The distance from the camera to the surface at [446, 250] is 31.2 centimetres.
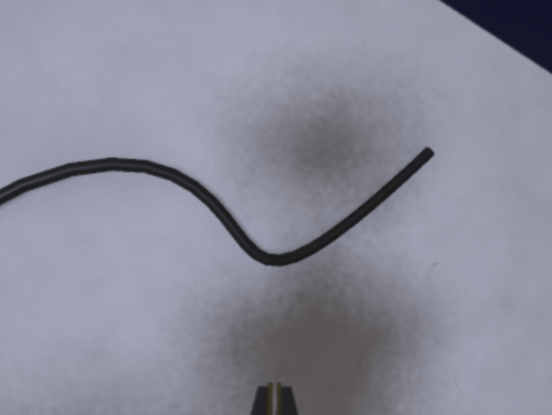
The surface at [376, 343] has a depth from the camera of 30.2 centimetres.
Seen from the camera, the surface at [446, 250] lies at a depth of 31.2 centimetres.
